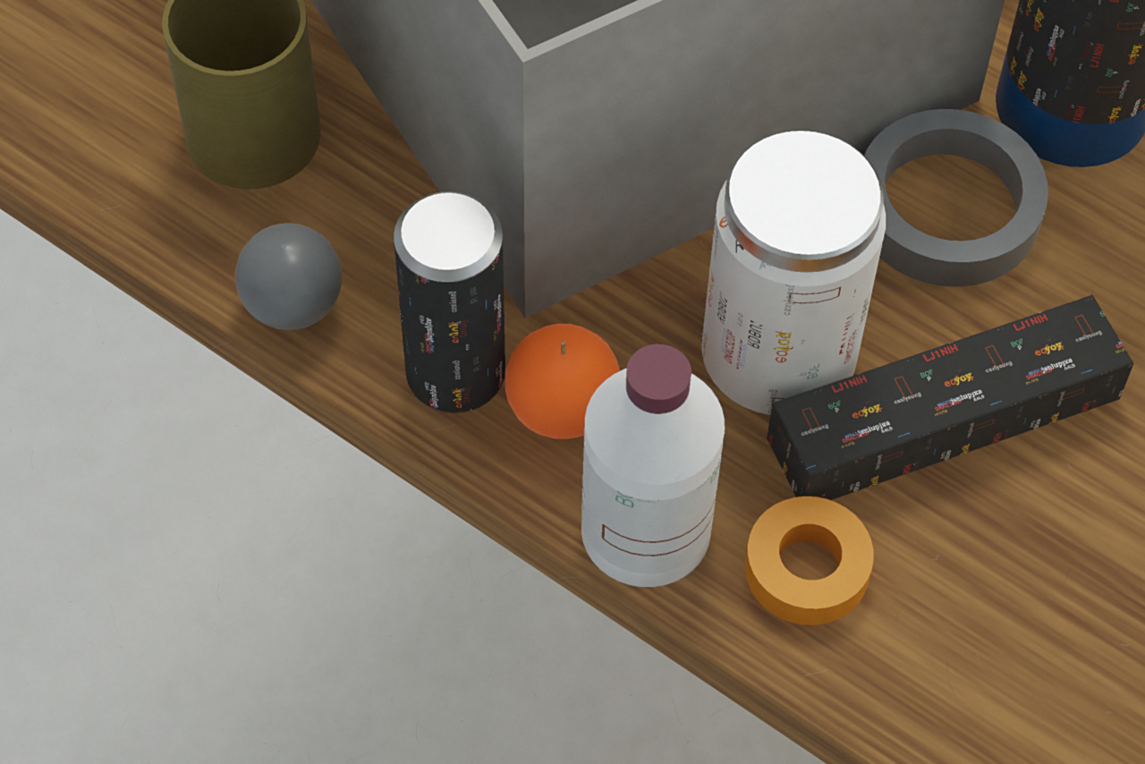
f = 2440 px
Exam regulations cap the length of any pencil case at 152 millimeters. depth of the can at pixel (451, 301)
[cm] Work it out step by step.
True size ≈ 5.1 cm
Endpoints: (400, 303), (503, 300)
Size in the image = √((503 − 400)² + (303 − 300)²) = 103 px
Depth = focal length × true size / size in the image = 2440 × 5.1 / 103 = 120.8 cm
